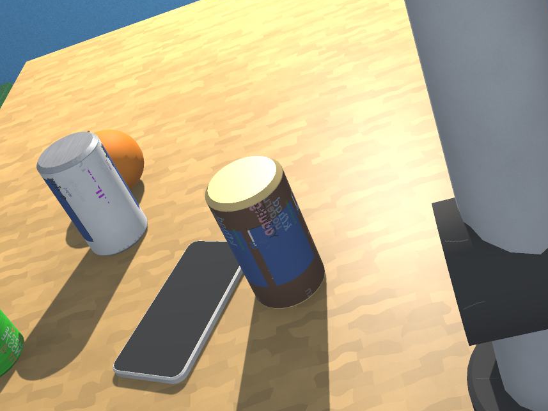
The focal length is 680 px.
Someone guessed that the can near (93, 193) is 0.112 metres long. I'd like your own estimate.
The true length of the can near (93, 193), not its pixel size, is 0.132 metres.
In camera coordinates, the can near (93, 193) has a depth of 0.672 metres.
